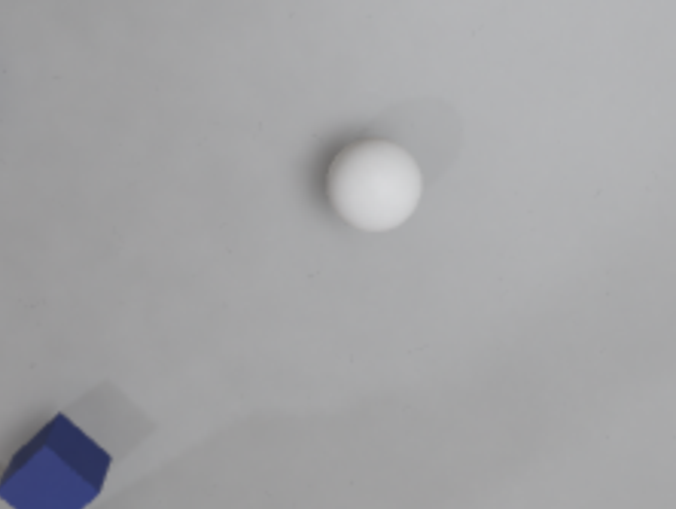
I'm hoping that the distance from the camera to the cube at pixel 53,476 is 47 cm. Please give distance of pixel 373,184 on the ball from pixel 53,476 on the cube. 18.9 cm
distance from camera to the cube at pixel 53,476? 42.1 cm
